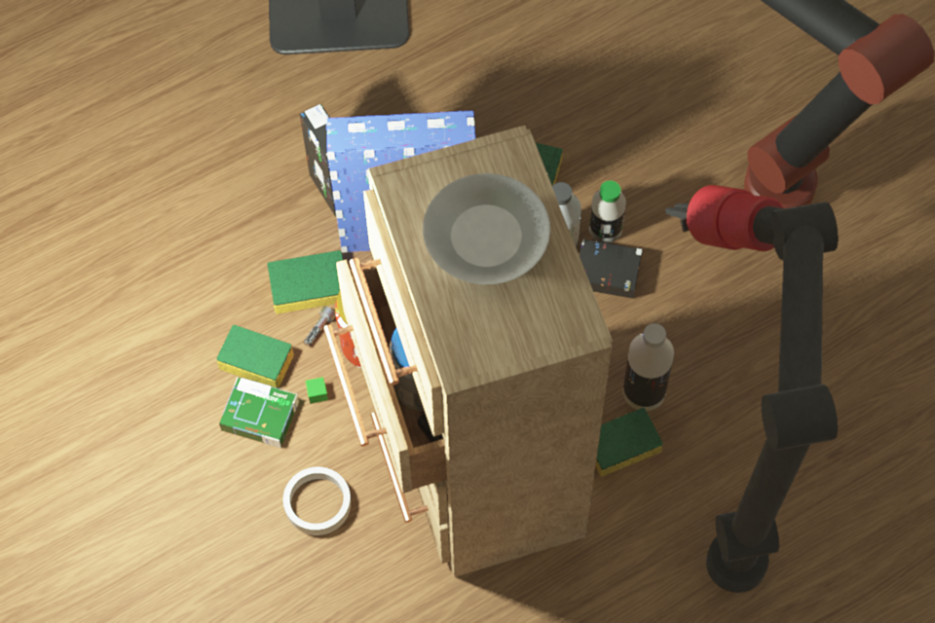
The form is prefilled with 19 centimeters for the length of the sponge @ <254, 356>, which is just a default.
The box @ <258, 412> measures 9 centimeters across.
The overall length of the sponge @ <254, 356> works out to 10 centimeters.
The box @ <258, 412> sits 266 centimeters from the camera.
